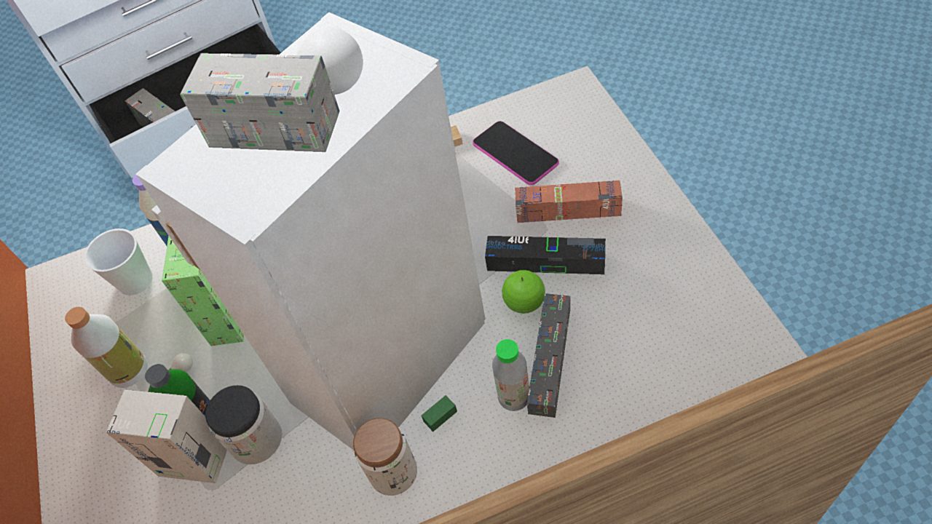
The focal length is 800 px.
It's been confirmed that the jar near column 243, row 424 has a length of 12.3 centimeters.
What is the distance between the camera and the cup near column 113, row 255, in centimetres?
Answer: About 136.8 centimeters.
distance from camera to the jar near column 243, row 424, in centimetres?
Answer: About 108.1 centimeters.
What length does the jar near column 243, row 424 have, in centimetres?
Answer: 12.3 centimeters.
